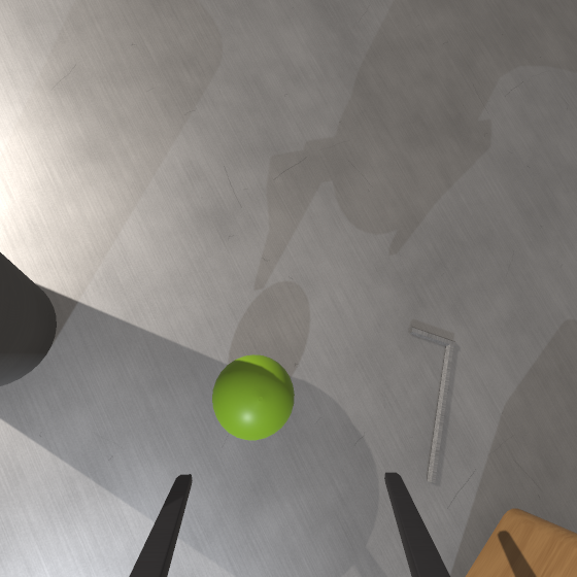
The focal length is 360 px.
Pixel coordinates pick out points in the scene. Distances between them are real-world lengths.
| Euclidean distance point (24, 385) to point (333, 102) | 9.9 in |
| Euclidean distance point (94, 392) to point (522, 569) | 9.2 in |
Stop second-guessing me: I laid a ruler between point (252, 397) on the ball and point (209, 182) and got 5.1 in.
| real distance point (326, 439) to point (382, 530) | 2.2 in |
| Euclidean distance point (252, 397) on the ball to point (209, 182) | 5.1 in |
